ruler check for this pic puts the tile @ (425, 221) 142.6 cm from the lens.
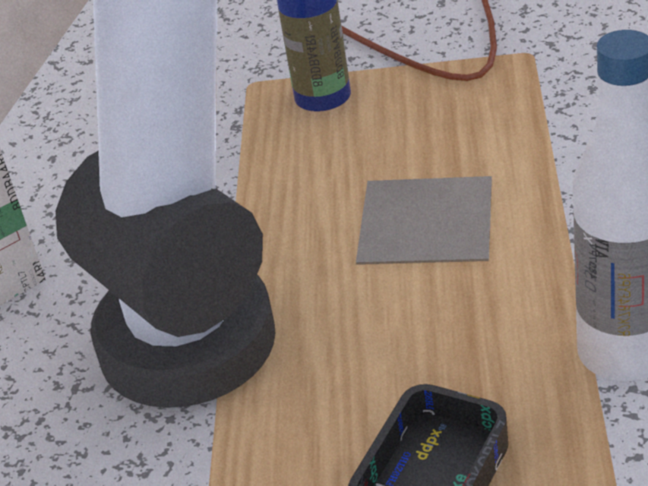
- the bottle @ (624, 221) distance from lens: 111.3 cm
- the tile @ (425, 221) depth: 142.6 cm
